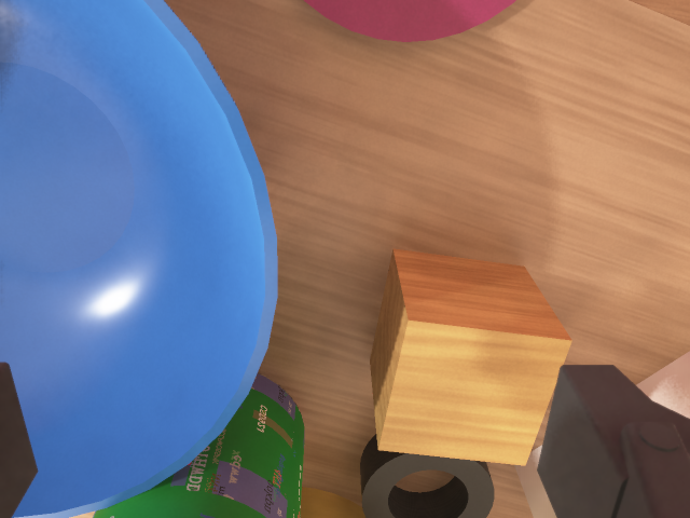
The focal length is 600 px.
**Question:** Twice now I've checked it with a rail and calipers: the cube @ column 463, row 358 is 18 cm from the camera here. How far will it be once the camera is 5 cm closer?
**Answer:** That comes to 13 cm.

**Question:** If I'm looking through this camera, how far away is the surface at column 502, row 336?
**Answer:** 17.7 cm.

